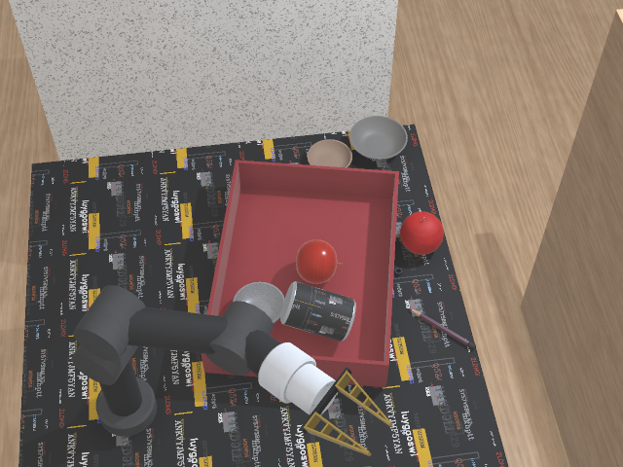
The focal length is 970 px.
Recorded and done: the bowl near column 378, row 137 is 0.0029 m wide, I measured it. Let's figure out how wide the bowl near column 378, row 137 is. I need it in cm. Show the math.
0.0029 m can't be right, so I'll go by the picture.
Distance from the camera ≈ 188.1 cm
Edge pixels: (349, 138), (407, 138)
Size in pixels = 407 - 349 = 58 px
Real size = distance from the camera · size in pixels / focal length = 188.1 · 58 / 970 = 11.2 cm
